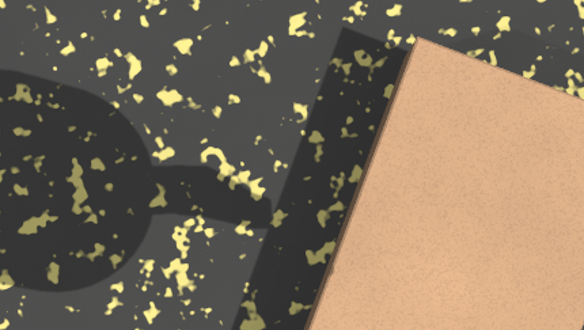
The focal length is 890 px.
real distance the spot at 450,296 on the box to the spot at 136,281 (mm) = 146
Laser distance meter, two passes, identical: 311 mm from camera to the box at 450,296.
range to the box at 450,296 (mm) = 311
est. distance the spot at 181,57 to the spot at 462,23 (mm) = 121
